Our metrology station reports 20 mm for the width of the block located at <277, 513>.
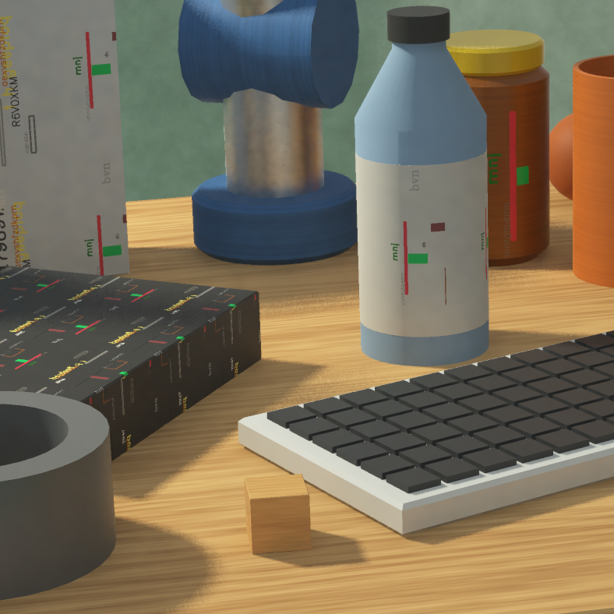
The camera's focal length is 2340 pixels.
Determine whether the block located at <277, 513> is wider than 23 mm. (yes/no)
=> No.
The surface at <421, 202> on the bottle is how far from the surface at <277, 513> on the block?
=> 194 mm.
